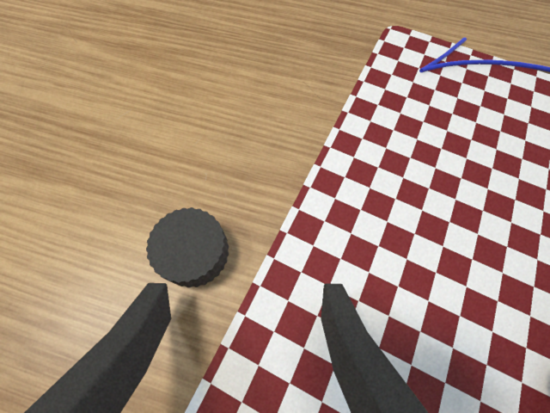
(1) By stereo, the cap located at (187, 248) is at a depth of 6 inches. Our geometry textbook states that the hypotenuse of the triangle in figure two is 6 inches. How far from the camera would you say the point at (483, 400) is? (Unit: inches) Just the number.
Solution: 6
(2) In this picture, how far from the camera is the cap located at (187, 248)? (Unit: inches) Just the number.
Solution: 6
